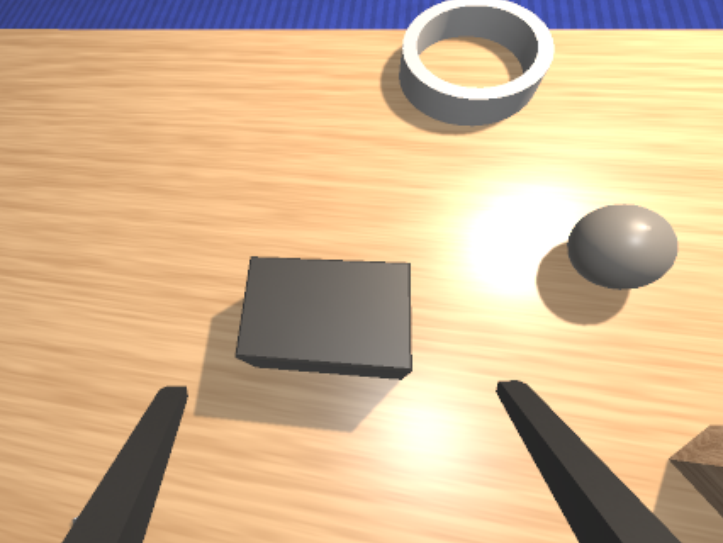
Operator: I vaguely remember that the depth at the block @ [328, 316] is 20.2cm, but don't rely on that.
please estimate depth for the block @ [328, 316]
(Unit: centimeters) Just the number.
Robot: 17.7
